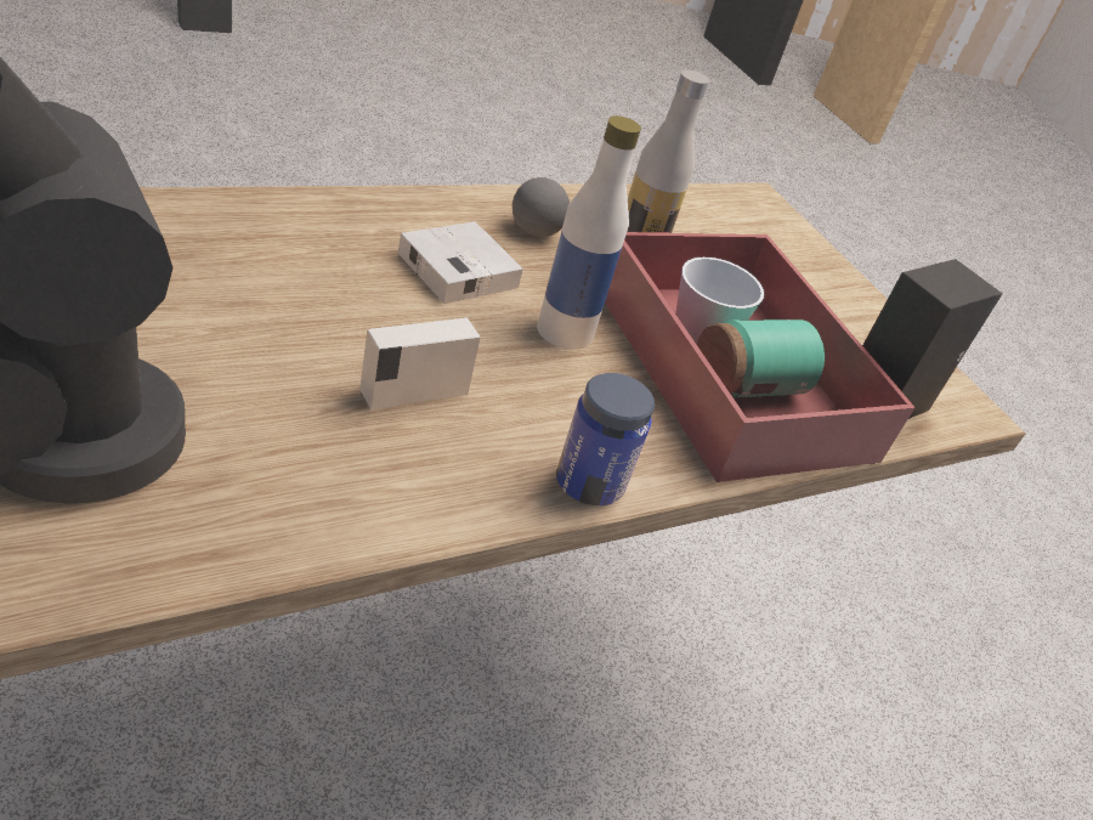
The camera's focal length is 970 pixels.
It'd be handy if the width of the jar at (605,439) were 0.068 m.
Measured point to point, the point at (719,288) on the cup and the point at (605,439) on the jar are 0.35 m apart.
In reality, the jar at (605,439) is 0.059 m wide.
